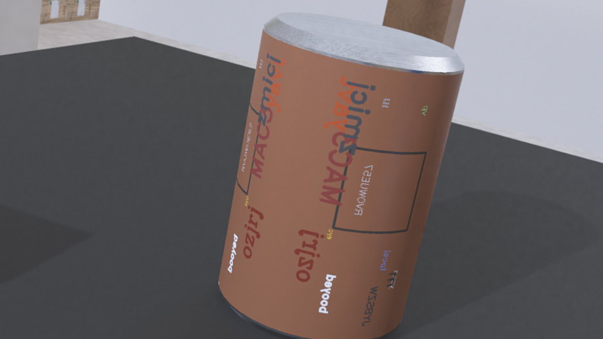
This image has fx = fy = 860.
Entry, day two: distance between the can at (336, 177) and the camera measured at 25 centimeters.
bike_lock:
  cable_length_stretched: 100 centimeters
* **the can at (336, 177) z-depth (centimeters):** 25
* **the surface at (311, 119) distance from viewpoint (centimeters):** 25
